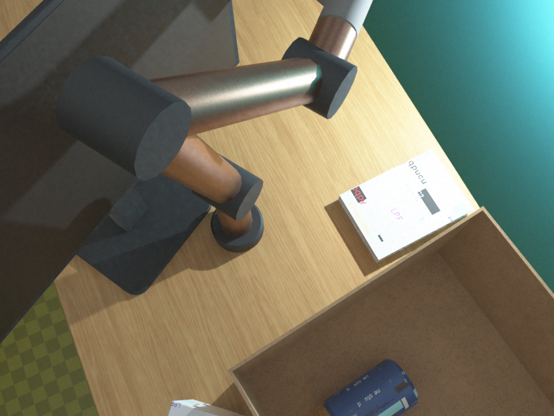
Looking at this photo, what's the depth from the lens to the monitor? ~65.8 centimeters
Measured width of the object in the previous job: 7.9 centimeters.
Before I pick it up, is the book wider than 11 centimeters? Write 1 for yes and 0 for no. 1
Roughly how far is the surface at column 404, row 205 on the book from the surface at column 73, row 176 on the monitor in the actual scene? ~54.6 centimeters
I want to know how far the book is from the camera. ~91.6 centimeters
